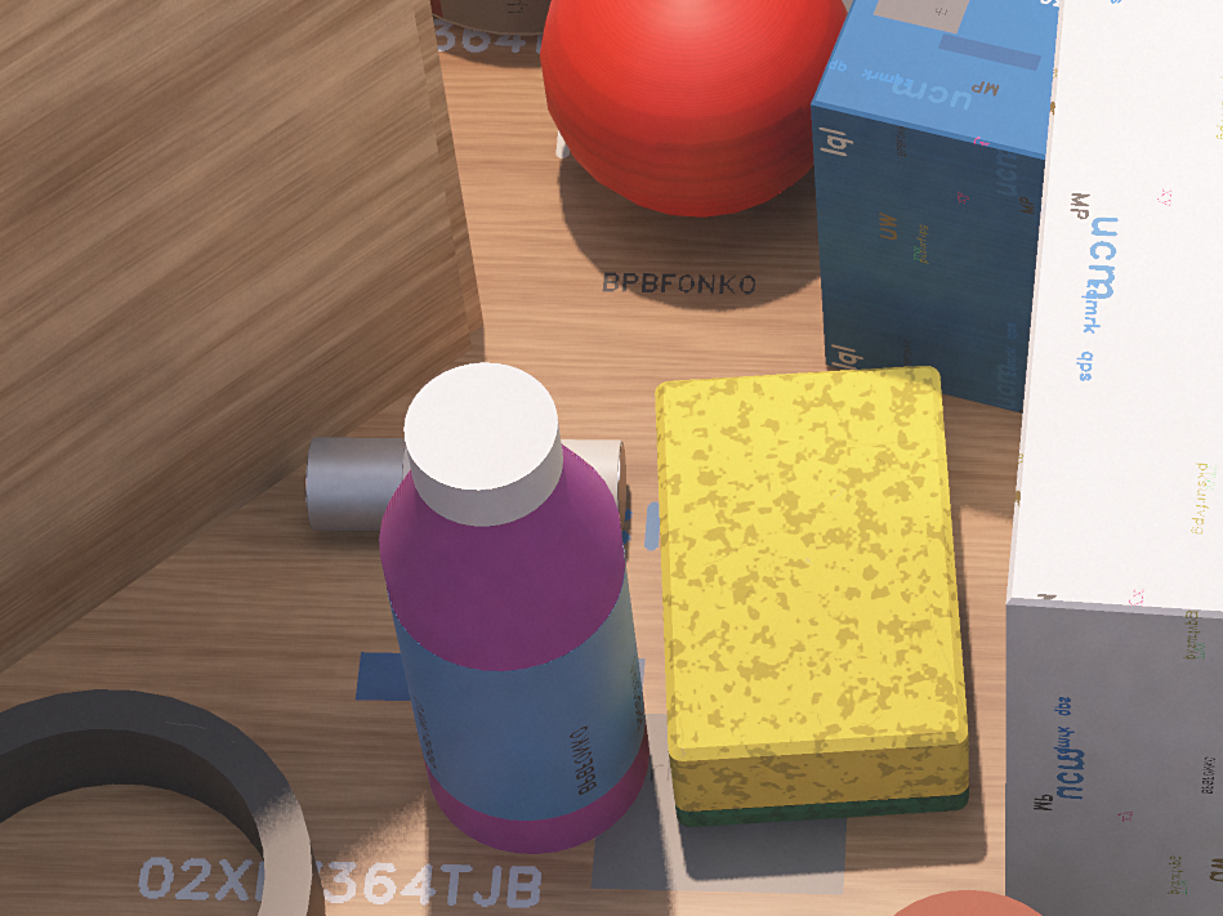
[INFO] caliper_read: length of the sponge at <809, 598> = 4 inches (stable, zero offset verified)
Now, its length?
4 inches.
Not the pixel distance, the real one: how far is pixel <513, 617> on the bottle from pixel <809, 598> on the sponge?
Straight line: 3.7 inches.
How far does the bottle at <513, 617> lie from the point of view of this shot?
The depth is 35.4 inches.
